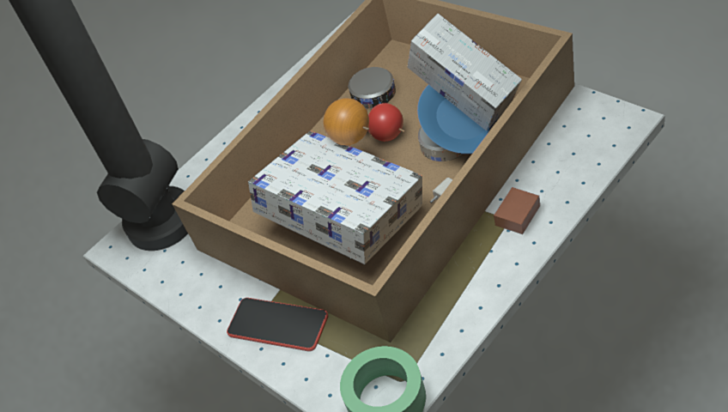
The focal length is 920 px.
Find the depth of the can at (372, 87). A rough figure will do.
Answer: 6 feet from the camera.
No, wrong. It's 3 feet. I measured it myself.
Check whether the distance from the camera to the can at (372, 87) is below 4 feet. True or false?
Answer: True.
